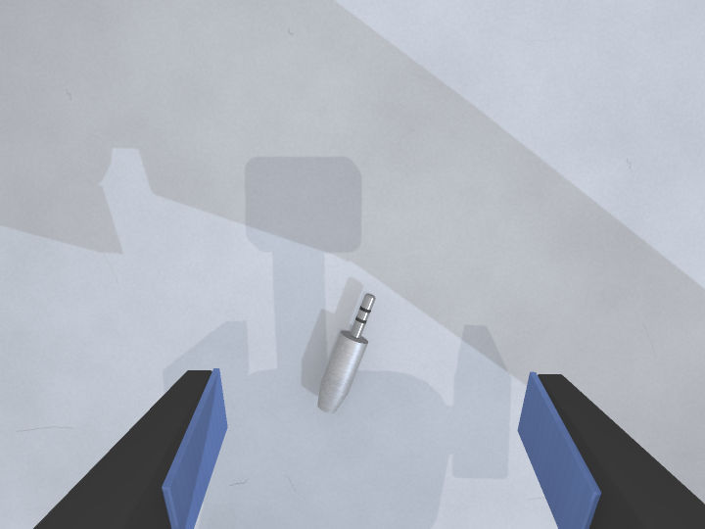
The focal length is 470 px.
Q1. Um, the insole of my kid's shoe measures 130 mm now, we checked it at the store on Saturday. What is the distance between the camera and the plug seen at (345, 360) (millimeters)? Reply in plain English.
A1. Relative to the camera, the plug seen at (345, 360) sits at a depth of 139 millimetres.

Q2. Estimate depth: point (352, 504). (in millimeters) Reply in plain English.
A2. Point (352, 504) sits 154 millimetres from the camera.

